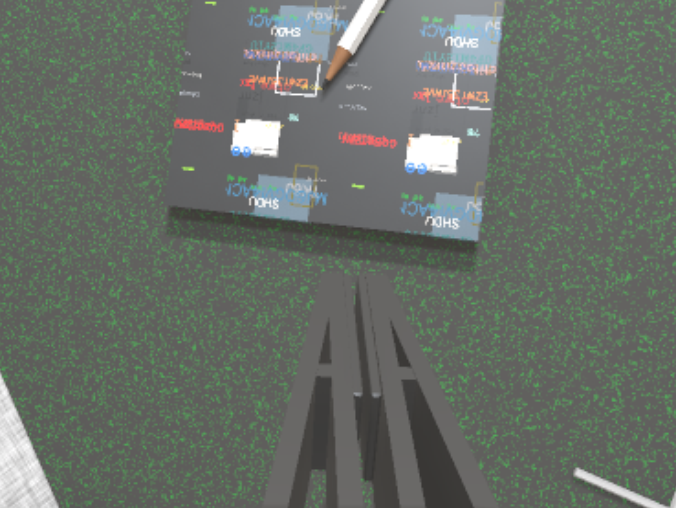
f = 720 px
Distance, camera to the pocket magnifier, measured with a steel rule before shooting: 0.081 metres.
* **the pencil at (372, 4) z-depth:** 0.354 metres
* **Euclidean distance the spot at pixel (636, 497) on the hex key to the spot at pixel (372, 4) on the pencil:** 0.266 metres
